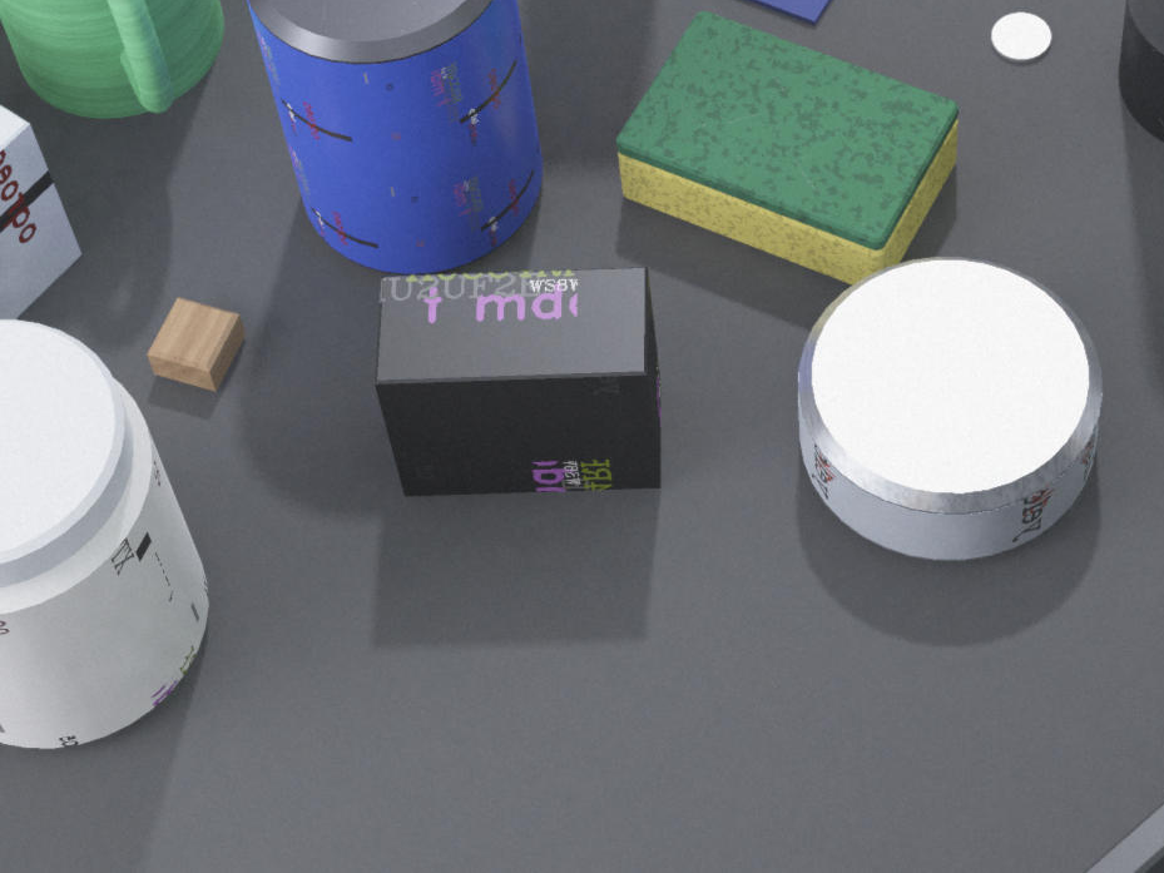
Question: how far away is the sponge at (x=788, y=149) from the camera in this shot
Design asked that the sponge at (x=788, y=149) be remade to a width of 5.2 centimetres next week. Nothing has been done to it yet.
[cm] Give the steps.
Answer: Actual span ≈ 6.3 cm
Edge pixels: (749, 245), (823, 54)
Span in pixels = √((823 - 749)² + (245 - 54)²) = 205 px
Focal length ≈ 2900 px
Depth = focal length · actual span / span in pixels = 2900 · 6.3 / 205 = 89.1 cm
